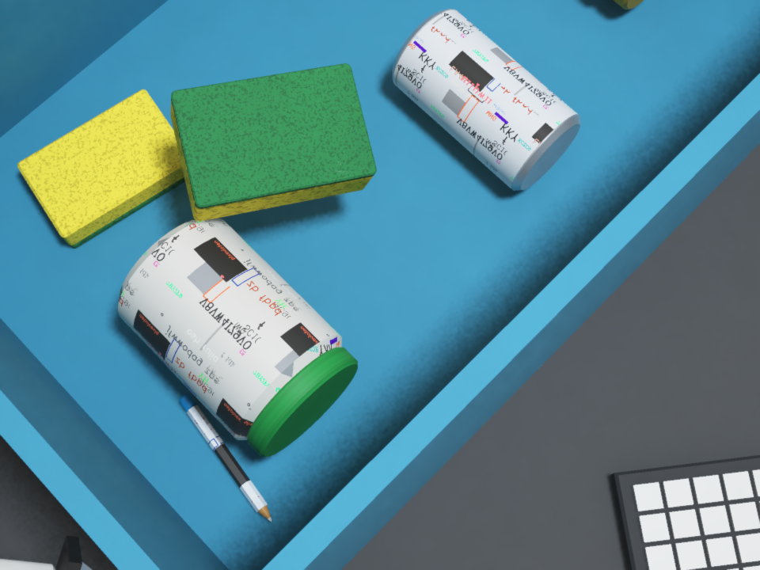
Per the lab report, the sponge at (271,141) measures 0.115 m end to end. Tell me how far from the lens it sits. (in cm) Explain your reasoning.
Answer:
True size: about 11.5 cm (from the question)
Opposite edges: (180, 157), (364, 121)
Size in pixels = sqrt((364 - 180)^2 + (157 - 121)^2) = 187 px
Focal length: about 1000 px
Distance from the camera = focal length * true size / size in pixels = 1000 * 11.5 / 187 = 61.5 cm
